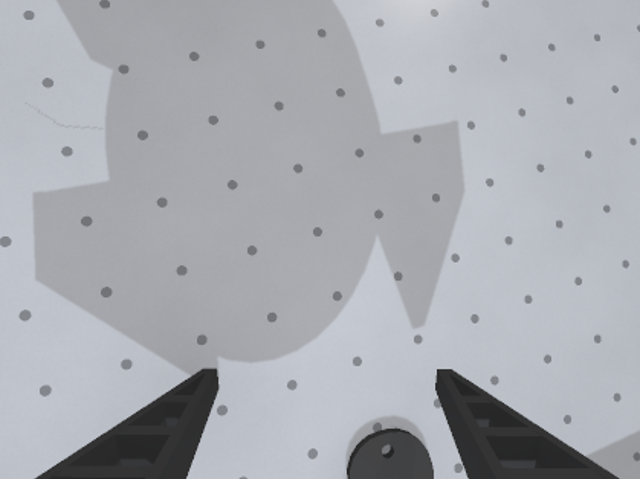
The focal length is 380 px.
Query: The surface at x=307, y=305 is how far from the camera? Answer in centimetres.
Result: 12.1 cm
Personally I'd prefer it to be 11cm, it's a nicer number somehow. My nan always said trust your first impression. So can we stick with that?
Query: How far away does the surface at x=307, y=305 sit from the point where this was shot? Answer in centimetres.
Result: 12.1 cm
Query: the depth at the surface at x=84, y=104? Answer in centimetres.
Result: 11.8 cm
